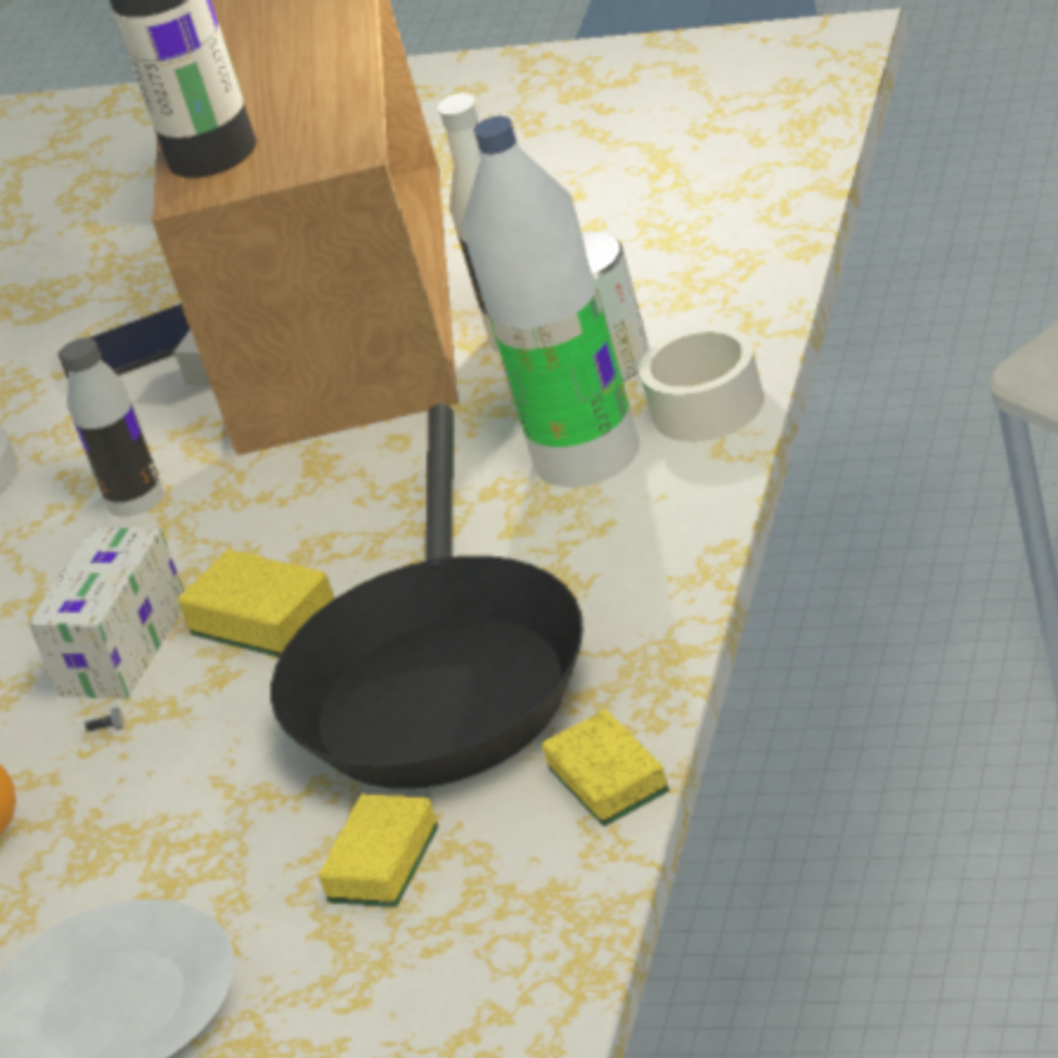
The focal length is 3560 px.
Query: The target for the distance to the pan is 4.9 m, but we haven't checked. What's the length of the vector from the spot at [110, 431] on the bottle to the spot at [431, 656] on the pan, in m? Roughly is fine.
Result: 0.4 m
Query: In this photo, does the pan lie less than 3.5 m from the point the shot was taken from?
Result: Yes
